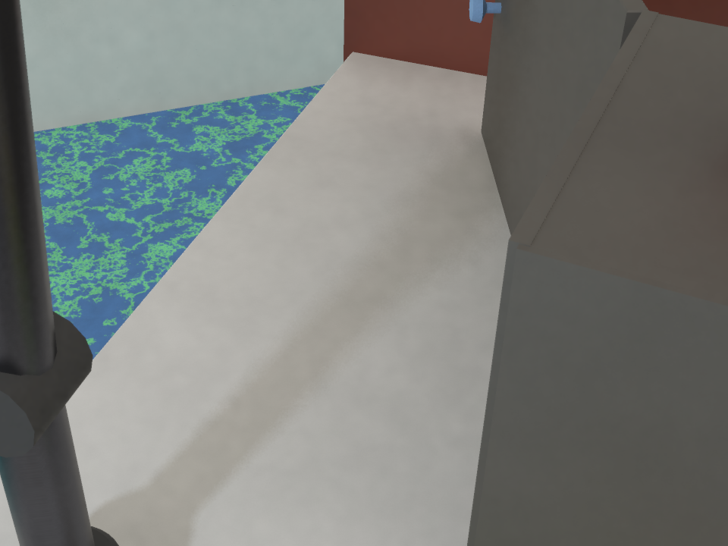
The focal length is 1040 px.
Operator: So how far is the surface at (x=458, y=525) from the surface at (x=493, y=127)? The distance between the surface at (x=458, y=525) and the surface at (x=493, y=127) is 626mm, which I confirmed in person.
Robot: 626mm
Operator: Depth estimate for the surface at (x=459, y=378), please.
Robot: 1074mm
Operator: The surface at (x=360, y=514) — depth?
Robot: 930mm
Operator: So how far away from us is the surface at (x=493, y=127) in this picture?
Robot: 1380mm
